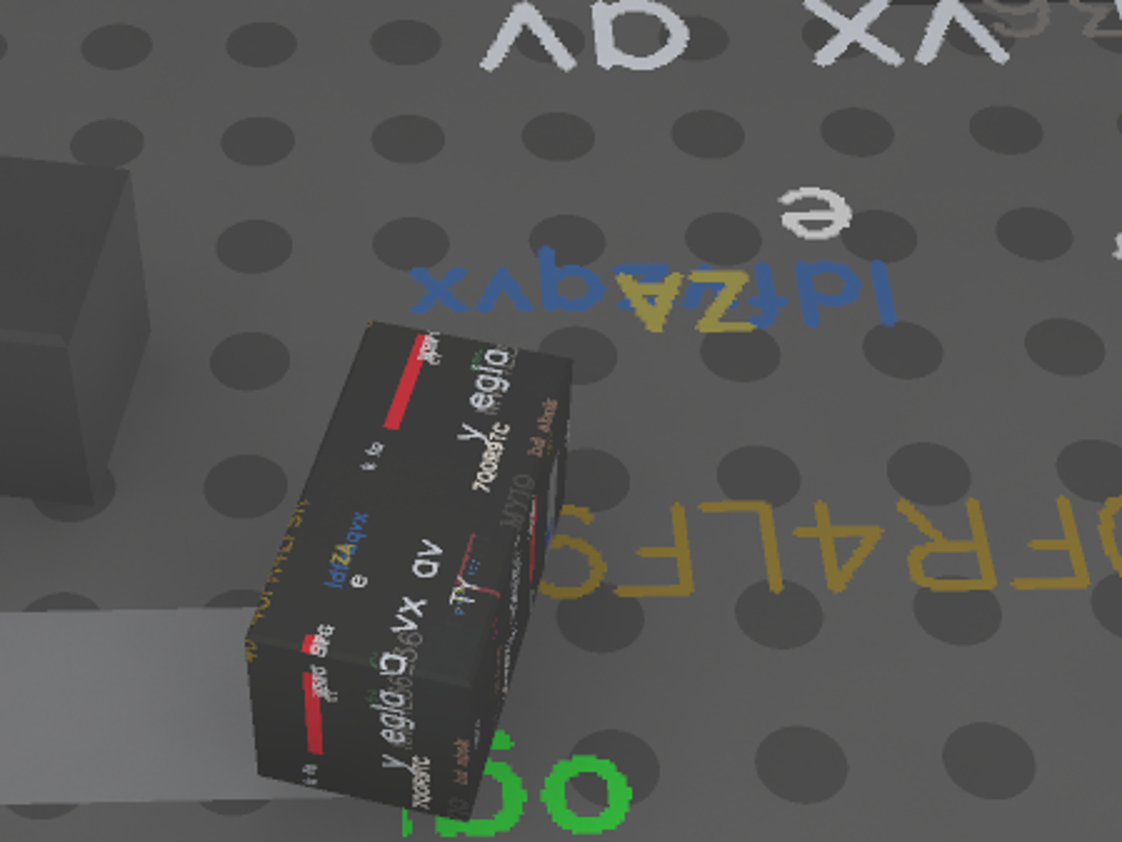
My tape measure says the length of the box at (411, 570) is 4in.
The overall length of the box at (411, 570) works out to 4in.
